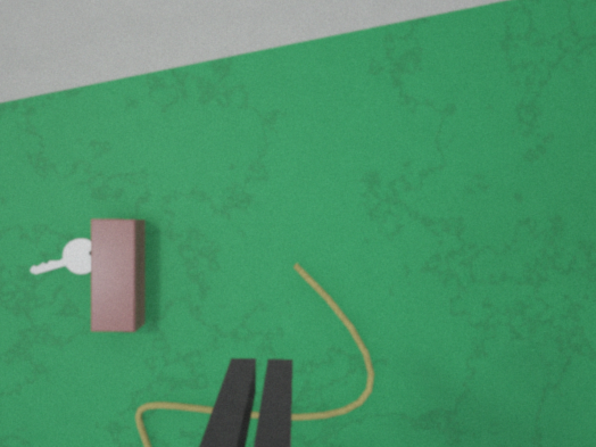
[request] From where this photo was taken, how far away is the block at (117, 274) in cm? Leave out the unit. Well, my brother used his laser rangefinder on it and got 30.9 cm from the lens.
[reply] 30.9
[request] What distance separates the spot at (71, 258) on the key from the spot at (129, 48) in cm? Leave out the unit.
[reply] 97
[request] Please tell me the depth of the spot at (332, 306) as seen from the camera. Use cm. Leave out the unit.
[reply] 34
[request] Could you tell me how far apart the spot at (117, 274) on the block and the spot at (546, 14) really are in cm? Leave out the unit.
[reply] 39.2
